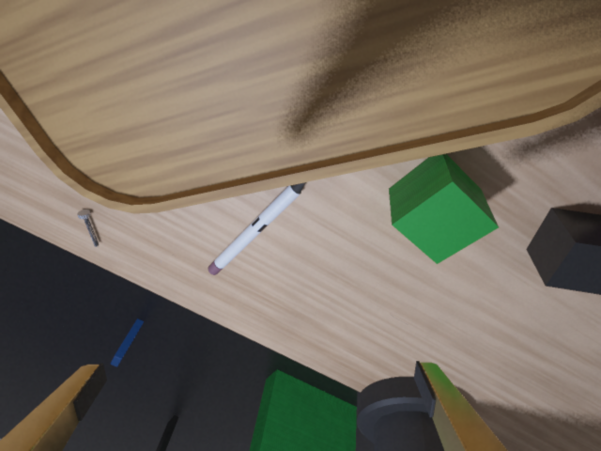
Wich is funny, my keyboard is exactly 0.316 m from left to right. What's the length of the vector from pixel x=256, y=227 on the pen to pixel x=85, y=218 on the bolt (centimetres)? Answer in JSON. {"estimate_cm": 10.9}
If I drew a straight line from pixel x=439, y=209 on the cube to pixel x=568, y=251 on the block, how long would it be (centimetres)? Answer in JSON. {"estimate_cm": 6.5}
